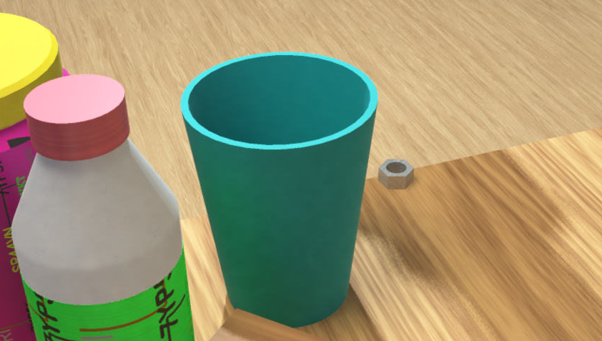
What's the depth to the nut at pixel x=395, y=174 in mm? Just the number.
494

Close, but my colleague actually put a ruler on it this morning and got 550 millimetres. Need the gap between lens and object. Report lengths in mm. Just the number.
550

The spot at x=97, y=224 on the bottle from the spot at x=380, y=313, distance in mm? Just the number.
187

